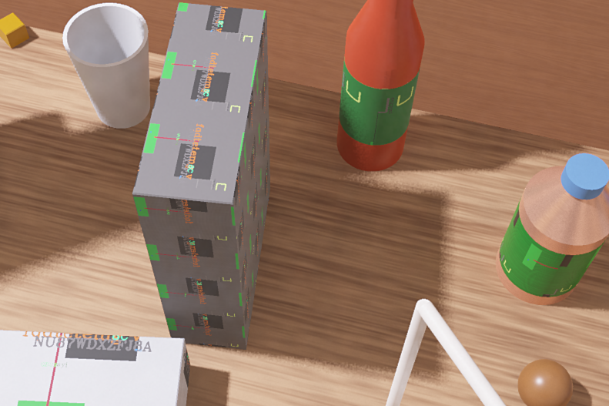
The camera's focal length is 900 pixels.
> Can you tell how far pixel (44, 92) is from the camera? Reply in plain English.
Its depth is about 82.8 cm.
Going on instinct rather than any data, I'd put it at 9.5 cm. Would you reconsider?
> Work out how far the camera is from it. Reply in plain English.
Pixel (44, 92) sits about 82.8 cm away.
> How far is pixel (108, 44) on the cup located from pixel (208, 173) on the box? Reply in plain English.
It's about 31.2 cm.
